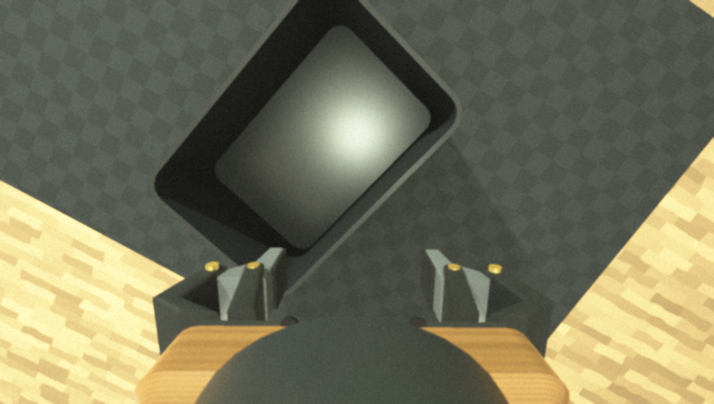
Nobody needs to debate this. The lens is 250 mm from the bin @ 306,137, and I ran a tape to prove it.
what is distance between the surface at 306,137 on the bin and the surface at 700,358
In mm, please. Around 382 mm.
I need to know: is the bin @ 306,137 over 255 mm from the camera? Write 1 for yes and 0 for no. 0
